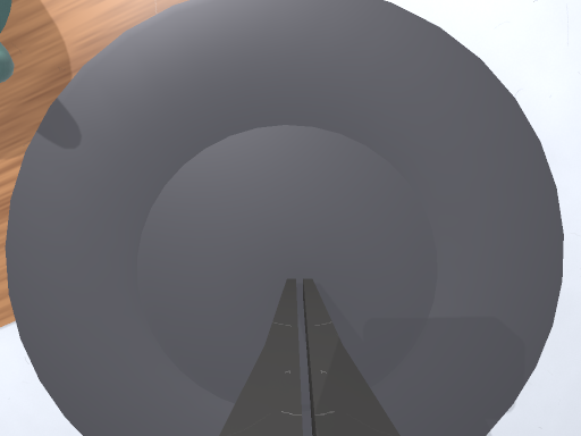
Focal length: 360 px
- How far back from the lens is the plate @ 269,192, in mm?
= 166
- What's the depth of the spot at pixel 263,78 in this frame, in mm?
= 152
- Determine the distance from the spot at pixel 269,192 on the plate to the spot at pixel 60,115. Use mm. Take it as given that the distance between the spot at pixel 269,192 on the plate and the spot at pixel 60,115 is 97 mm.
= 97
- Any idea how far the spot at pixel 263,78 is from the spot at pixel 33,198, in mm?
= 117
